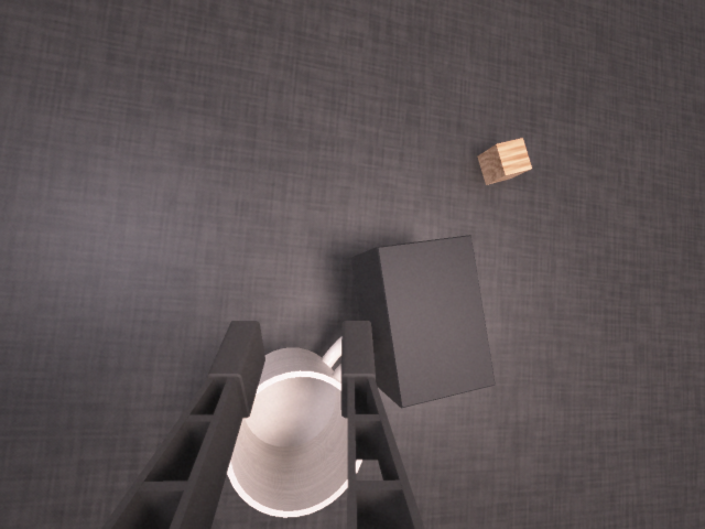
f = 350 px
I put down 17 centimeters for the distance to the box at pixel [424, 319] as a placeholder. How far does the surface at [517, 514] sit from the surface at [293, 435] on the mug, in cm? Approx. 22 centimeters.
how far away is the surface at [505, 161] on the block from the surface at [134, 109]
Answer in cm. Approx. 30 centimeters.
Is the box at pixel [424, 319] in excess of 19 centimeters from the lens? Yep.
